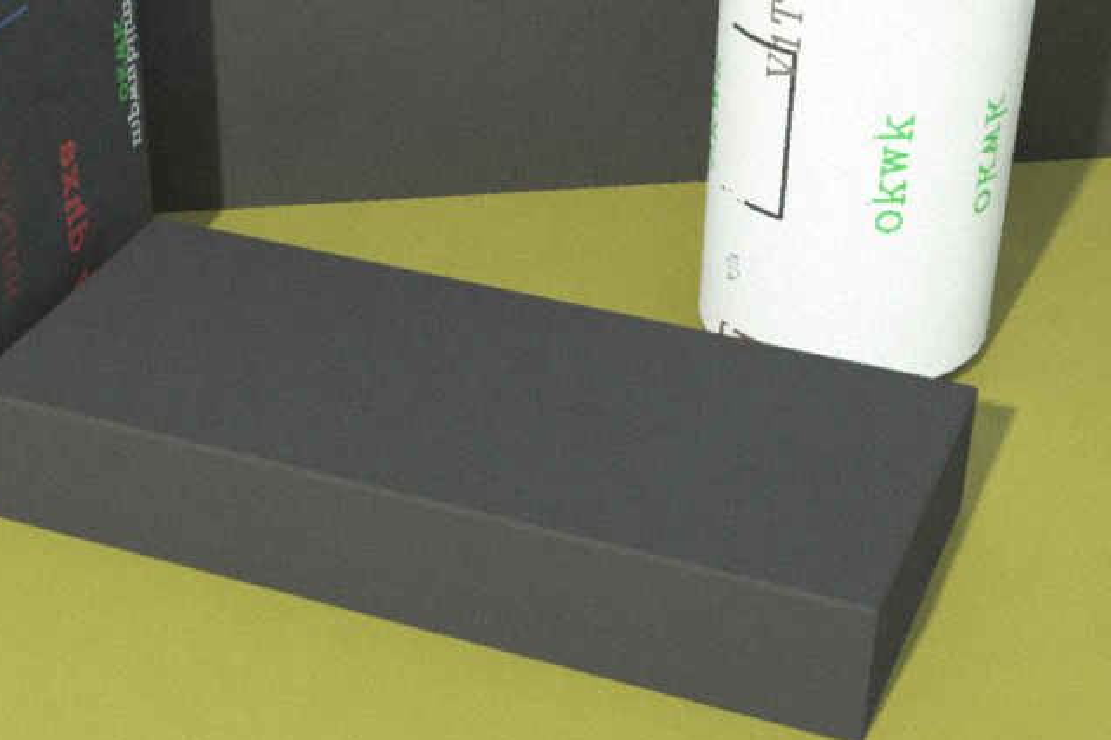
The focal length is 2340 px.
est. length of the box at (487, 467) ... 15.4 centimetres.
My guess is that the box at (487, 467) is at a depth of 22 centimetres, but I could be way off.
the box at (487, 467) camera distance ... 36.1 centimetres.
